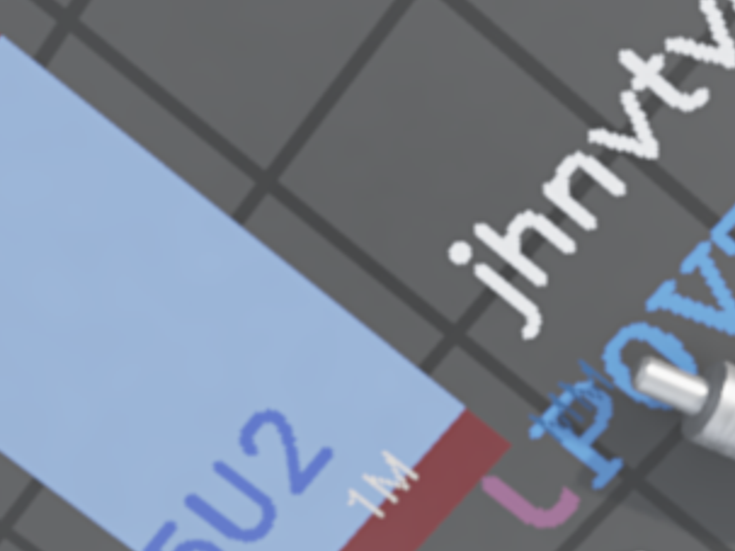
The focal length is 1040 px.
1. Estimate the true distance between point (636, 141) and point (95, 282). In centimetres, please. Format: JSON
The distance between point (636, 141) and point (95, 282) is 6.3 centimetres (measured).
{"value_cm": 6.3}
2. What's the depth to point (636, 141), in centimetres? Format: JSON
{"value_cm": 11.6}
